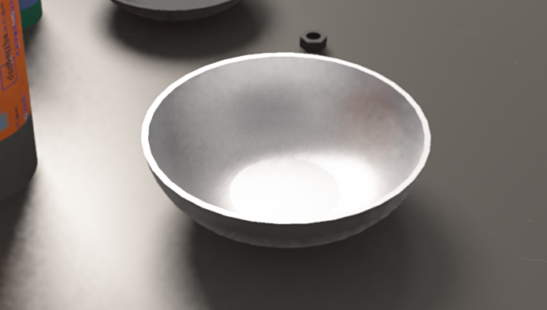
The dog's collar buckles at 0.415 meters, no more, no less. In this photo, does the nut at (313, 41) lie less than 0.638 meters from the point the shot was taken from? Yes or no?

No

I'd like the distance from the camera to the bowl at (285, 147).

0.769 meters

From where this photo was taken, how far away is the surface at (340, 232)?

0.662 meters

